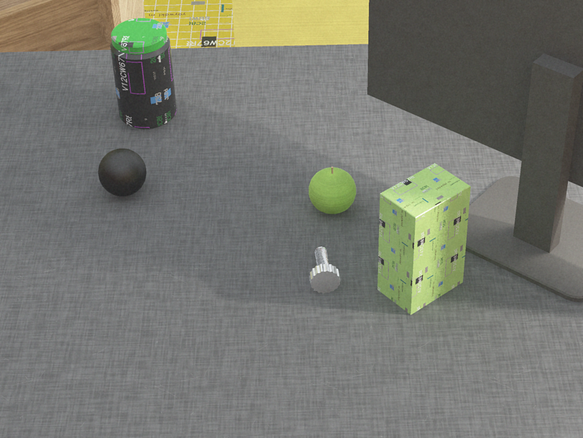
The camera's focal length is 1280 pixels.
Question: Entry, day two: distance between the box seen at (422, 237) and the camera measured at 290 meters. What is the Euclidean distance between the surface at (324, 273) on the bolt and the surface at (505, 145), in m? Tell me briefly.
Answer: About 0.29 meters.

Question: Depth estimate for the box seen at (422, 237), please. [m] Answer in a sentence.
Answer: 290 meters can't be right. It looks like about 1.53 meters.

